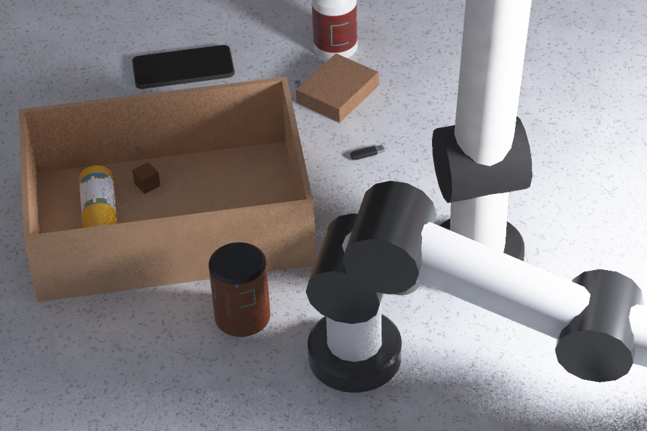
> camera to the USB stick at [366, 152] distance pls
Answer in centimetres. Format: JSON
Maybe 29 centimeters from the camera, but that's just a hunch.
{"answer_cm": 245}
